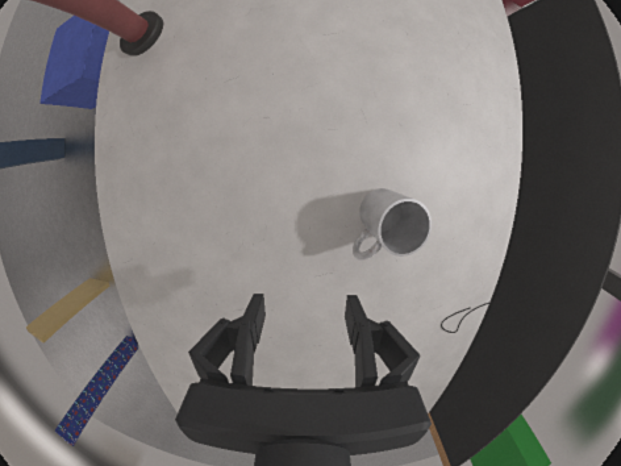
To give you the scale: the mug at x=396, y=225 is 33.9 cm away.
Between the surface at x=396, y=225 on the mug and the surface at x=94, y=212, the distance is 169.1 cm.
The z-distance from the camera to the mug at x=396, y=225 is 33.9 cm.
